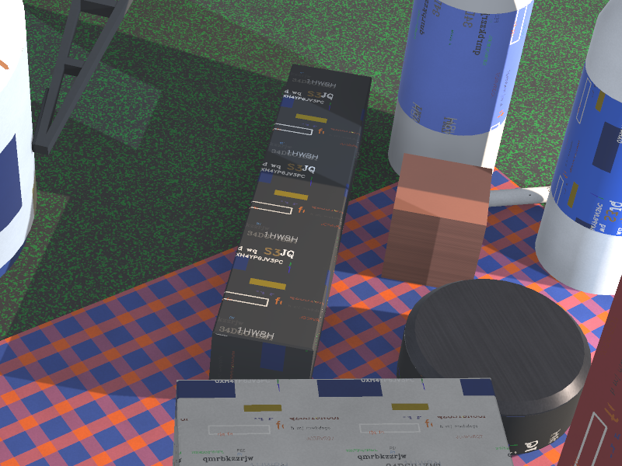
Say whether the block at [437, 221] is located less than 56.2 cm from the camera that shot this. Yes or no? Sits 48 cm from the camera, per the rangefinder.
yes
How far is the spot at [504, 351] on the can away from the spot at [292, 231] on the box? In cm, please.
8.6
